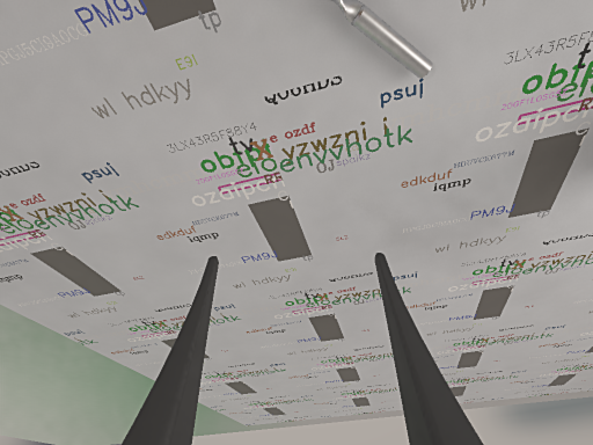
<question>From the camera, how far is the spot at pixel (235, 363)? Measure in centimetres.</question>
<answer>The camera is 50.7 cm from the spot at pixel (235, 363).</answer>
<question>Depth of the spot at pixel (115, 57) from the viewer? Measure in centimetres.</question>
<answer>The depth is 16.6 cm.</answer>
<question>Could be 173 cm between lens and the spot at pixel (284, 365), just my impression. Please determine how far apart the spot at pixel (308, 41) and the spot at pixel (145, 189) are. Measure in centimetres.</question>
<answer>The distance is about 15.4 cm.</answer>
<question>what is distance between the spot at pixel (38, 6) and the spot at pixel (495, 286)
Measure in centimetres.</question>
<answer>Roughly 44.2 cm.</answer>
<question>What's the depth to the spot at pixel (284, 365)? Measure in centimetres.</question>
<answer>52.4 cm or so.</answer>
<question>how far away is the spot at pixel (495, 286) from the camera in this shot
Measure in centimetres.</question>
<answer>35.9 cm from the camera.</answer>
